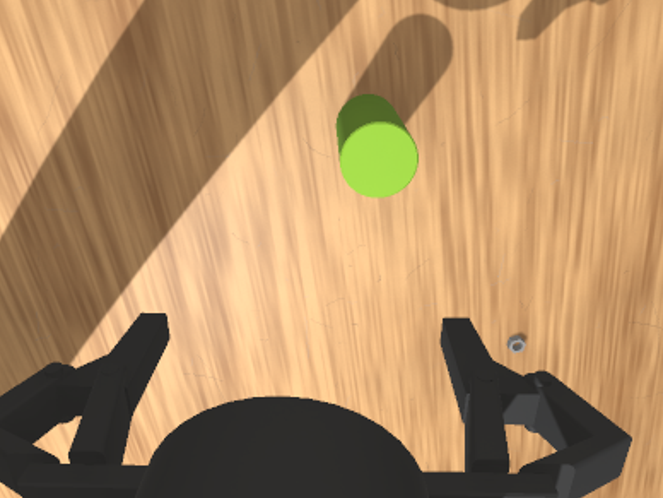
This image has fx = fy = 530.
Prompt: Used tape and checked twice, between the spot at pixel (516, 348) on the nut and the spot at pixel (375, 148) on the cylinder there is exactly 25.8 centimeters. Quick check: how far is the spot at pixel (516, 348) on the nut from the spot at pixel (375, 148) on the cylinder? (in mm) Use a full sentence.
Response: Measured in 3D, the distance from the spot at pixel (516, 348) on the nut to the spot at pixel (375, 148) on the cylinder is 258mm.

